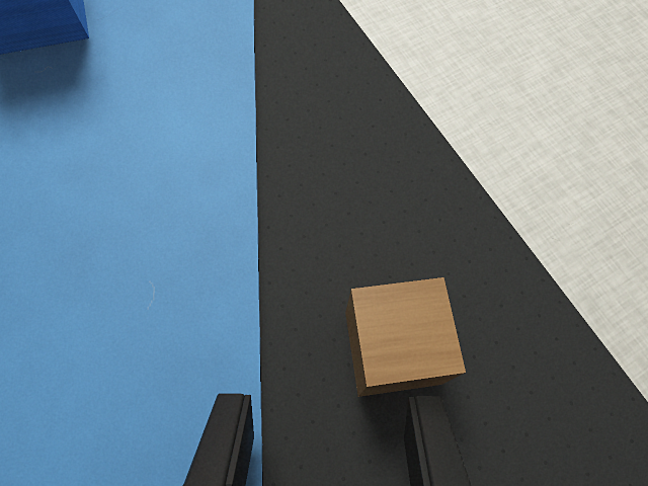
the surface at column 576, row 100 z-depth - 37.8 in
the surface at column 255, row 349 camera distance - 6.6 in
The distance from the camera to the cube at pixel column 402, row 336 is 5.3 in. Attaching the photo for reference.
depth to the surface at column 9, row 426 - 5.8 in
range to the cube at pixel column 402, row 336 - 5.3 in
